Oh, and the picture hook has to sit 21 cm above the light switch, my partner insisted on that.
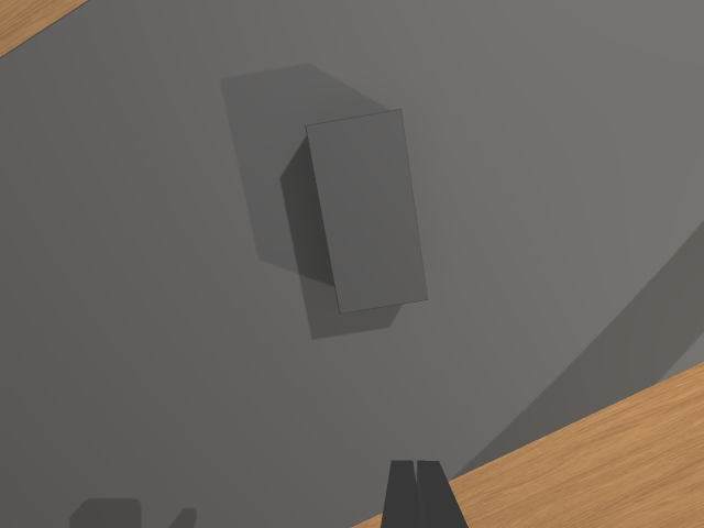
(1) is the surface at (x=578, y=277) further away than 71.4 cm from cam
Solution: nope
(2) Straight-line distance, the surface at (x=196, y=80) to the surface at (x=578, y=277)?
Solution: I'd say 36.4 cm.
